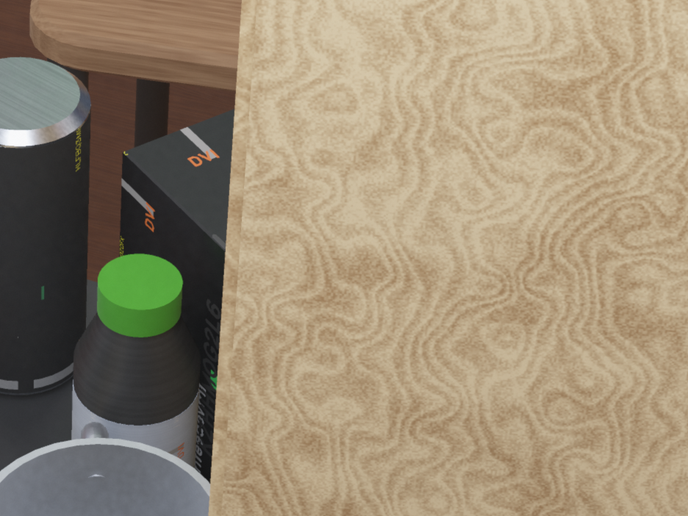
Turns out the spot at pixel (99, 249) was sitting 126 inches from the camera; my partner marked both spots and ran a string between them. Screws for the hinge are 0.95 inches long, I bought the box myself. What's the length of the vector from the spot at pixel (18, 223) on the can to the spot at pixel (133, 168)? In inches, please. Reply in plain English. Straight-line distance, the spot at pixel (18, 223) on the can to the spot at pixel (133, 168): 3 inches.
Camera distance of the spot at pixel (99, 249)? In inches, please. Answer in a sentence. The camera sees the spot at pixel (99, 249) at a depth of 126 inches.
